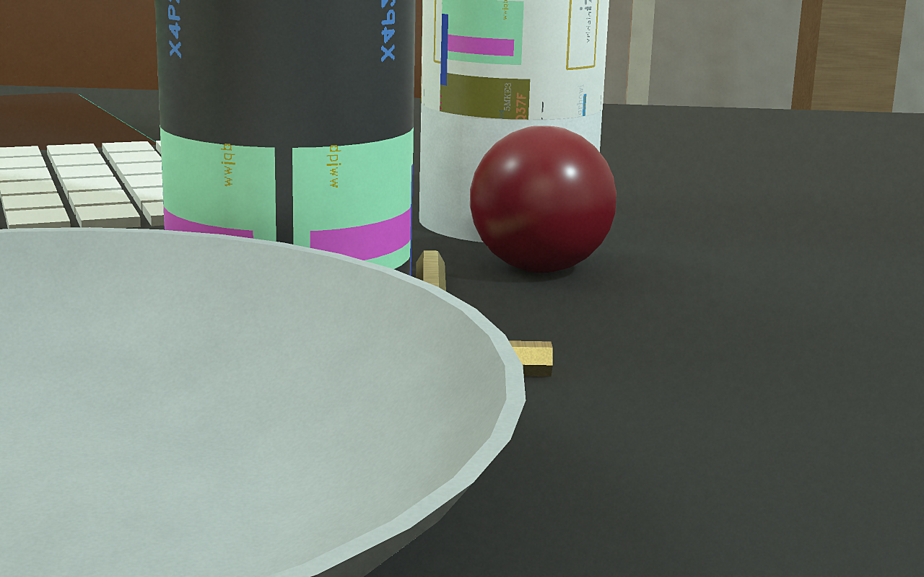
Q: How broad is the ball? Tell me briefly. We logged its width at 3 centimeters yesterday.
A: 3 centimeters
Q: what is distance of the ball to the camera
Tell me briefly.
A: The camera is 25.7 centimeters from the ball.
